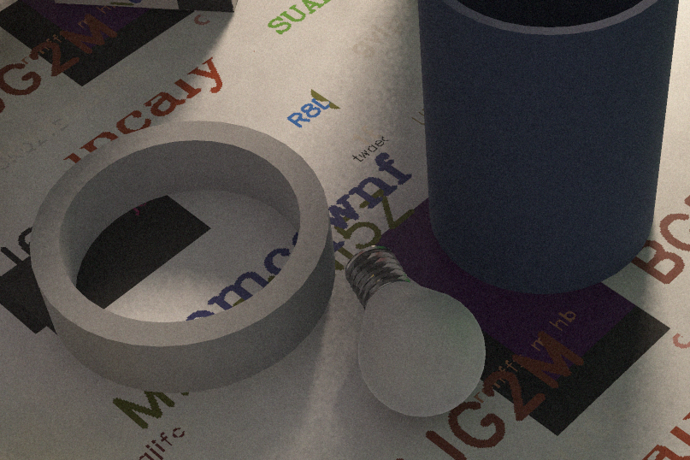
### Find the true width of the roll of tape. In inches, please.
3.6 inches

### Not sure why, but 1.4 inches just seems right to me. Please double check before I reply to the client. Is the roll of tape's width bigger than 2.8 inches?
Yep

